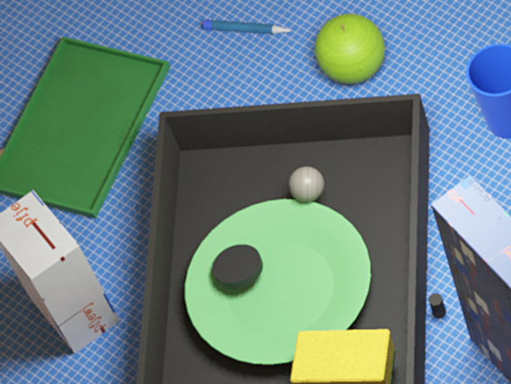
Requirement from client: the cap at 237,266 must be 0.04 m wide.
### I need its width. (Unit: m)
0.05 m, roughly.

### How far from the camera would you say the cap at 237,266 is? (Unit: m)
2.69 m.

